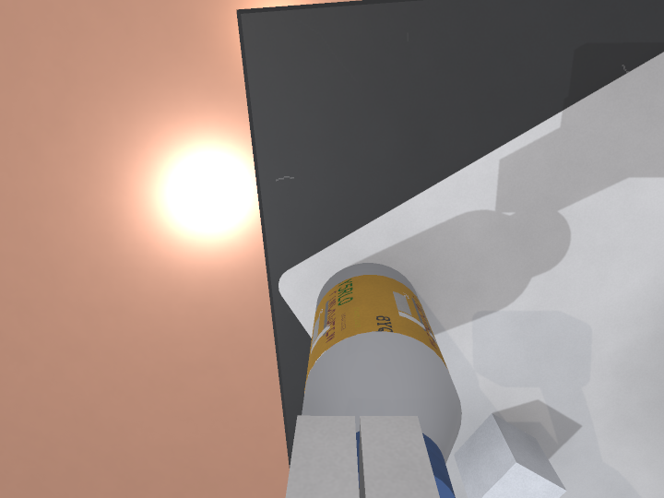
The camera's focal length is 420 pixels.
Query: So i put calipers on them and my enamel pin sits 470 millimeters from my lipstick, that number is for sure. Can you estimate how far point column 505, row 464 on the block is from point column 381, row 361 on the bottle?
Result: Roughly 116 millimeters in a straight line.
